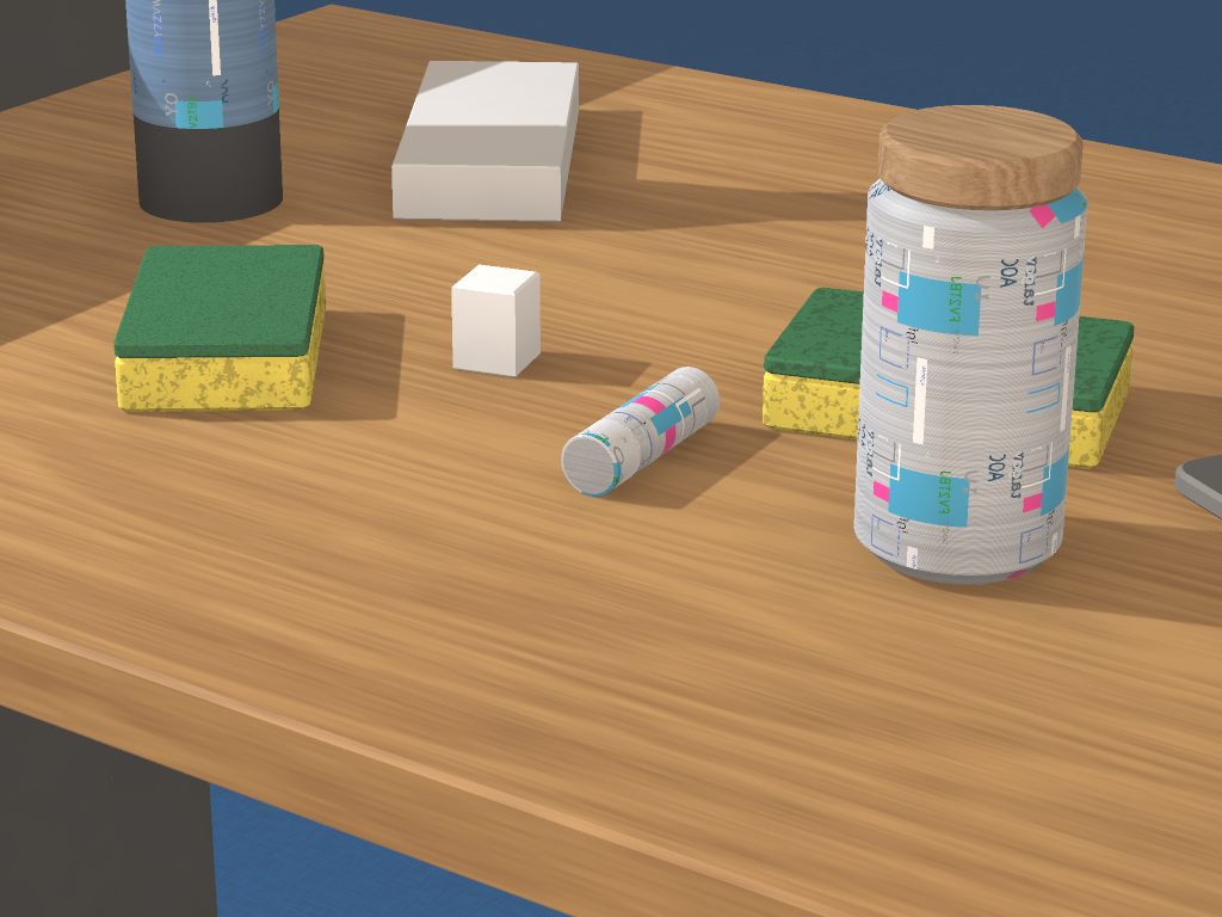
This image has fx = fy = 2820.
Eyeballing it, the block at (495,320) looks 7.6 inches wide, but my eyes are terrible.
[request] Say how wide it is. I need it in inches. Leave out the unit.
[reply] 1.3
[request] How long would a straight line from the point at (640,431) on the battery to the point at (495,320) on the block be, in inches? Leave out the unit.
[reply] 4.1
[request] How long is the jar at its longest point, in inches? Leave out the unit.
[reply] 5.6
